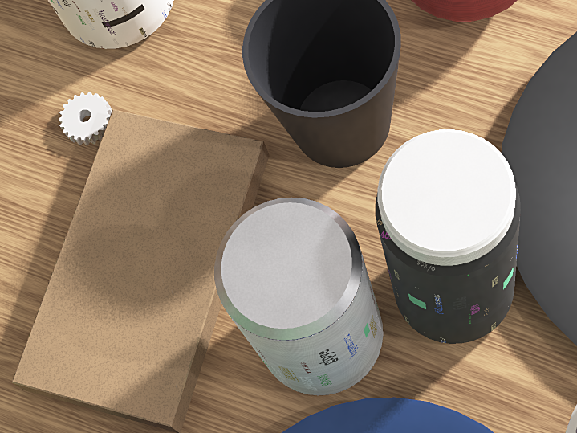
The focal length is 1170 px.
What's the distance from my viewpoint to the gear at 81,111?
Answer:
Roughly 0.688m.
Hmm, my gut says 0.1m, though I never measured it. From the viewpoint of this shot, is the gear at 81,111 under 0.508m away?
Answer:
No.
